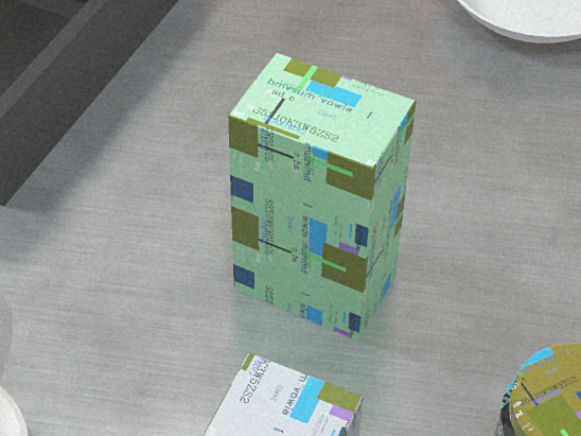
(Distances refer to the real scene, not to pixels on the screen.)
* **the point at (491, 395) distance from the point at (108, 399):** 23.8 cm
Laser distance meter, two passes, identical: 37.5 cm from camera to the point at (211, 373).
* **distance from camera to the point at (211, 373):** 37.5 cm
